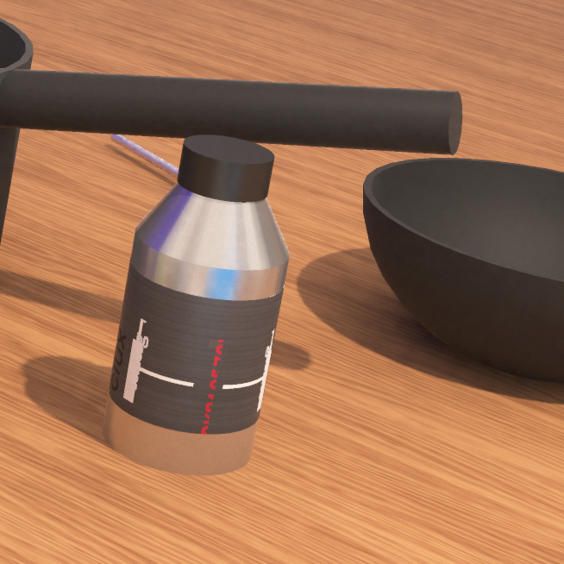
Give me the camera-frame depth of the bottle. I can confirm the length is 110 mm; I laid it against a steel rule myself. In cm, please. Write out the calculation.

True size = 11.0 cm (from the question)
Edge pixels: (170, 472), (231, 137)
Size in the image = sqrt((231 - 170)**2 + (472 - 137)**2) = 341 px
Focal length ~ 2010 px
Distance = focal length * true size / size in the image = 2010 * 11.0 / 341 = 64.8 cm
